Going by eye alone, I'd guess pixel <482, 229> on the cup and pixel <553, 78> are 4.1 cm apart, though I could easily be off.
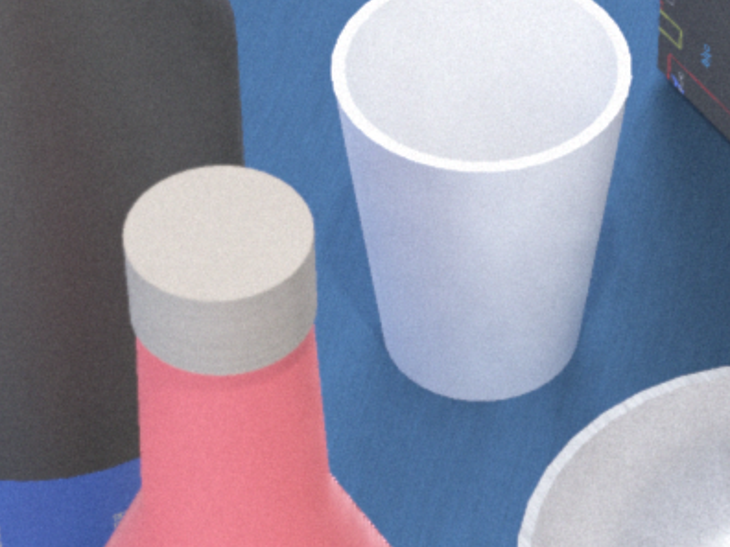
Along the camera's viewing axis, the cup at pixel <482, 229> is 91.3 cm out.
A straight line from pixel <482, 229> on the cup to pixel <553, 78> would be 6.1 cm long.
